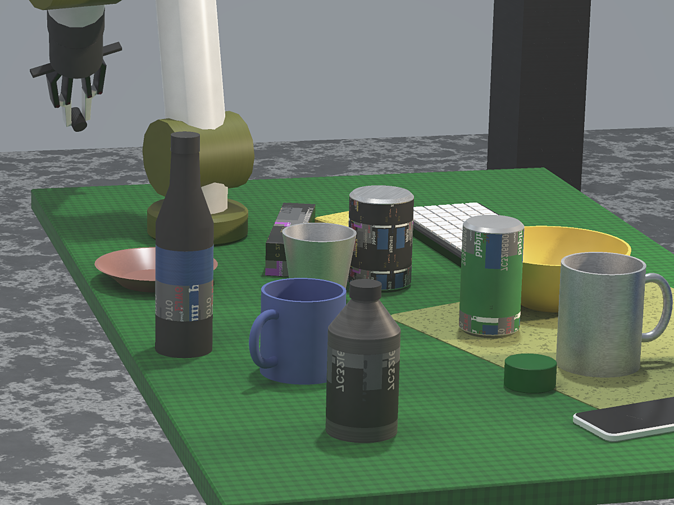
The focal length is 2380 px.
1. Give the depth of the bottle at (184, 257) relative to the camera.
The distance from the camera to the bottle at (184, 257) is 2.44 m.
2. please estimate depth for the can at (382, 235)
The z-distance from the camera to the can at (382, 235) is 2.69 m.
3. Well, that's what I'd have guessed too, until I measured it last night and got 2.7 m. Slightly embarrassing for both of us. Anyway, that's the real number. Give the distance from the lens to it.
The can at (382, 235) sits 2.7 m from the camera.
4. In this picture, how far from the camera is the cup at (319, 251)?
The depth of the cup at (319, 251) is 2.64 m.
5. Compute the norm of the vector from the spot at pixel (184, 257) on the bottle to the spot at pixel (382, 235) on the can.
Going straight from the spot at pixel (184, 257) on the bottle to the spot at pixel (382, 235) on the can covers 0.33 m.
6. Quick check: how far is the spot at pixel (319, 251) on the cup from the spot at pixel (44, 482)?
The distance from the spot at pixel (319, 251) on the cup to the spot at pixel (44, 482) is 1.93 m.
